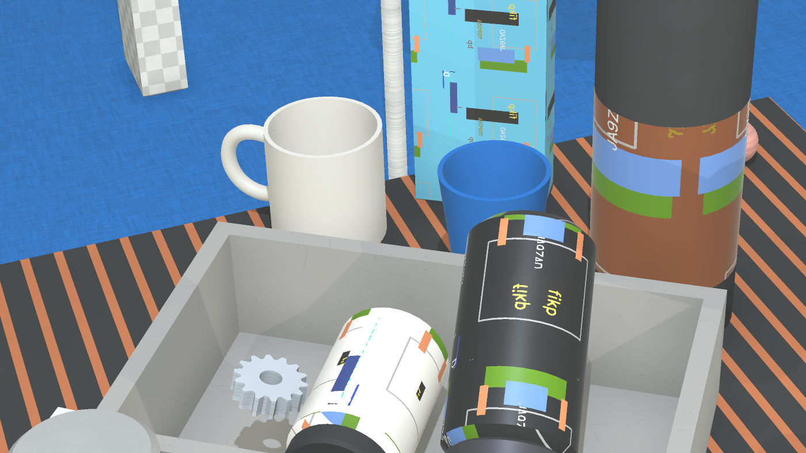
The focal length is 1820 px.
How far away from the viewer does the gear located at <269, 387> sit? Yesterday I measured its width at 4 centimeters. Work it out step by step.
Real size = 4.0 cm (your figure)
Endpoints: (232, 379), (305, 394)
Size in the image = √((305 - 232)² + (394 - 379)²) = 75 px
Distance from the camera = focal length · real size / size in the image = 1820 · 4.0 / 75 = 97.1 cm
